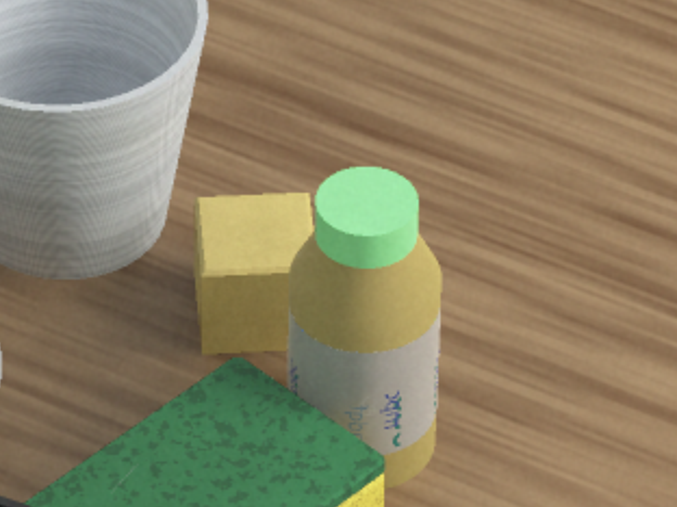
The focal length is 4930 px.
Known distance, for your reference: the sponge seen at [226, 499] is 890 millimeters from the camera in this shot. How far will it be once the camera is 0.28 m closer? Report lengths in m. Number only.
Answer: 0.61
